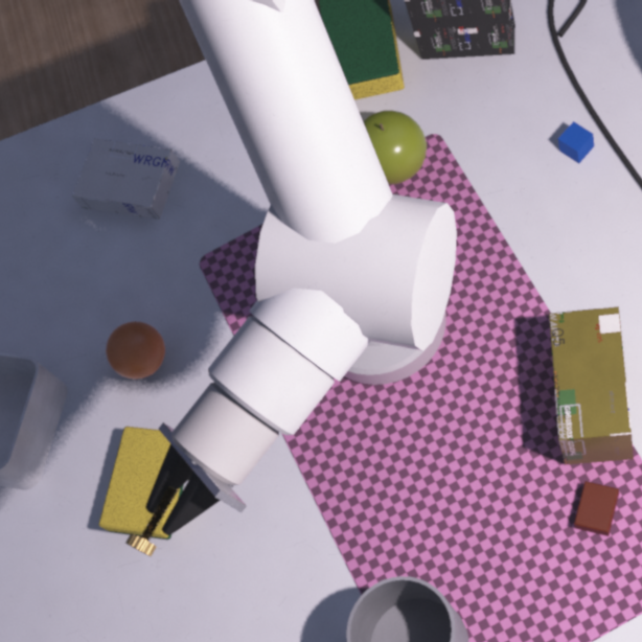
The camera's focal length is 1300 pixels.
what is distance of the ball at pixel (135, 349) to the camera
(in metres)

1.25 meters or so.

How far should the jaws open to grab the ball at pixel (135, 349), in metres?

That'd be about 0.056 meters.

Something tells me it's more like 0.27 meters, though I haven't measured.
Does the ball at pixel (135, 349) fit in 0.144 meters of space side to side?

Yes

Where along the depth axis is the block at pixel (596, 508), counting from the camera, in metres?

Its depth is about 1.16 meters.

